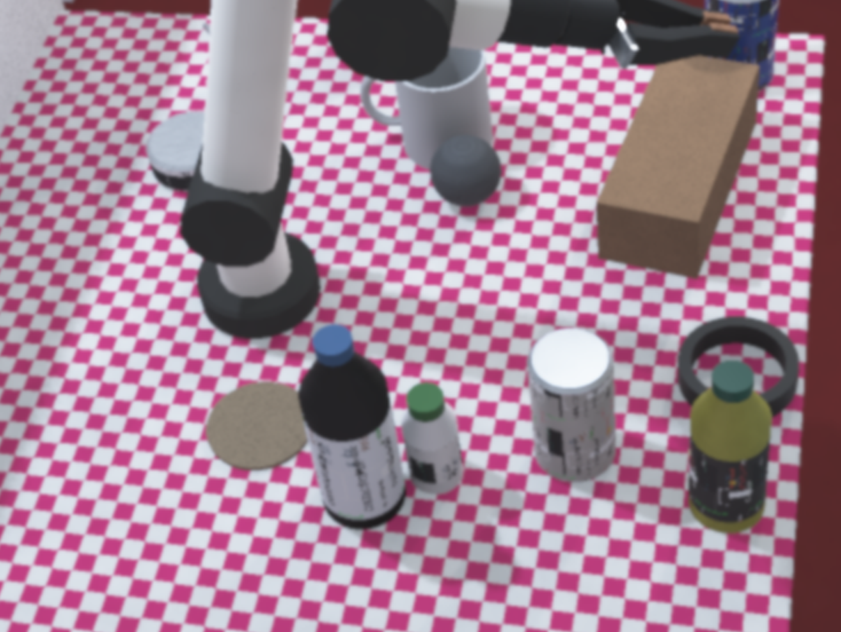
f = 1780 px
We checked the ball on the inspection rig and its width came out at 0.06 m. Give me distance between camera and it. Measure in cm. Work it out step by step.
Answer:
Physical size: about 6.0 cm (from the question)
Edge pixels: (440, 196), (491, 145)
Size in the image = sqrt((491 - 440)^2 + (196 - 145)^2) = 72 px
Distance = focal length * physical size / size in the image = 1780 * 6.0 / 72 = 148.3 cm
